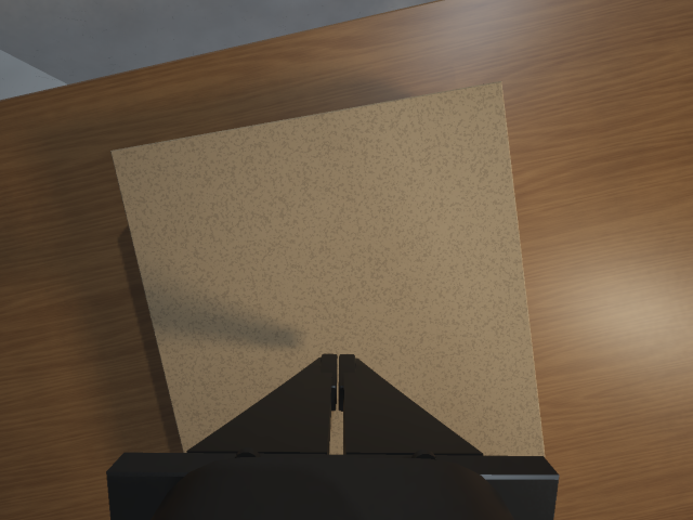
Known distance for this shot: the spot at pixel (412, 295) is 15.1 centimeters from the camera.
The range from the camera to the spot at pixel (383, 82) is 18.8 centimeters.
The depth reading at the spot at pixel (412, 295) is 15.1 centimeters.
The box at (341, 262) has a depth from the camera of 14.9 centimeters.
